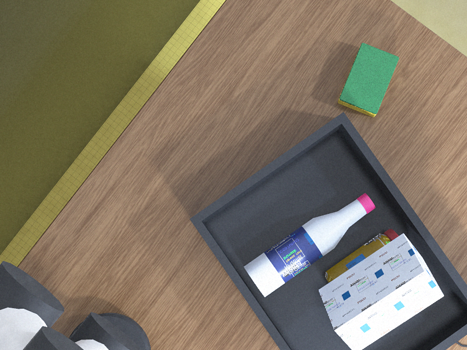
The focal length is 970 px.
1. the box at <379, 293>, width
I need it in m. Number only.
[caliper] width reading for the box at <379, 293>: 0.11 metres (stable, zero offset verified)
0.11
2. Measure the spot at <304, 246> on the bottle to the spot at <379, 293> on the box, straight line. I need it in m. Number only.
0.16
